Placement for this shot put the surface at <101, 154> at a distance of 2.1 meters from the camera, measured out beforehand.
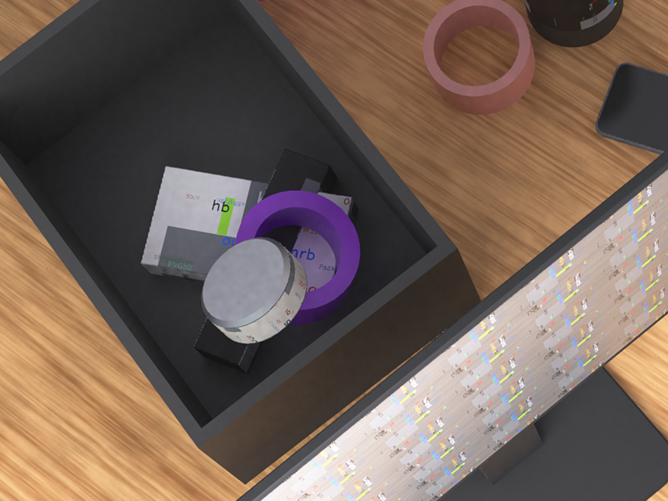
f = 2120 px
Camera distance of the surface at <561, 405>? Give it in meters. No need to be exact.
Approximately 1.9 meters
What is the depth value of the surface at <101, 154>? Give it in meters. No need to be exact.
2.1 meters
